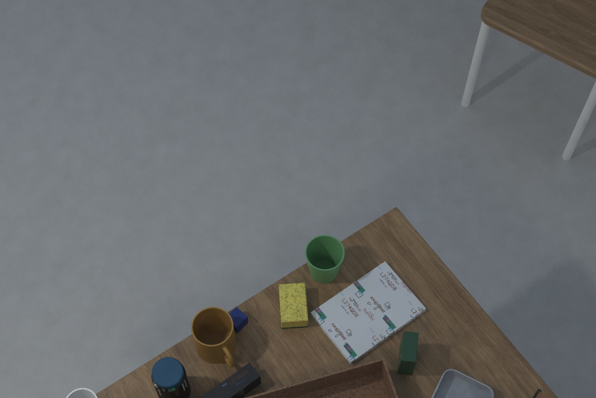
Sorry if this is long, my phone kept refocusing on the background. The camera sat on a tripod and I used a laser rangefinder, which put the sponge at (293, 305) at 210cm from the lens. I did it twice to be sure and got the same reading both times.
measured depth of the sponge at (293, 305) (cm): 210
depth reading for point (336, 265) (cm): 209
